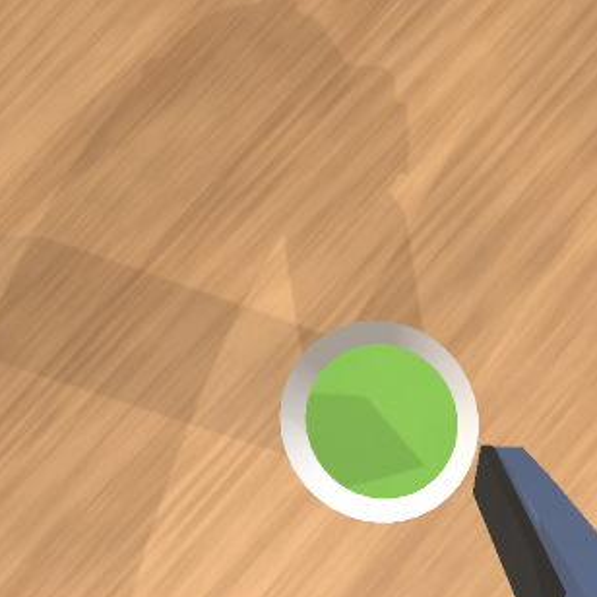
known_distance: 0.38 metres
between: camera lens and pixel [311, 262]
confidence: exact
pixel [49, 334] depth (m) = 0.39
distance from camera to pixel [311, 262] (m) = 0.38
